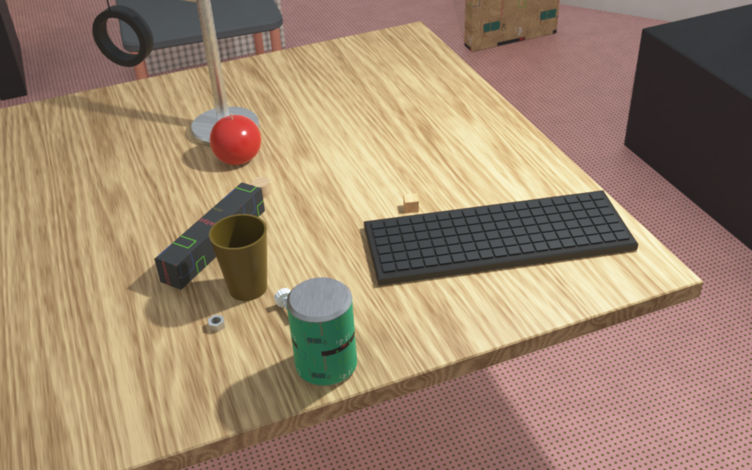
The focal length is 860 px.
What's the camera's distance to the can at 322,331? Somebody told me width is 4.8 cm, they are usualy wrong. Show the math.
Real size ≈ 7.2 cm
Endpoints: (290, 336), (354, 326)
Apparent size = √((354 − 290)² + (336 − 326)²) = 65 px
Distance from the camera = focal length × real size / apparent size = 860 × 7.2 / 65 = 95.3 cm
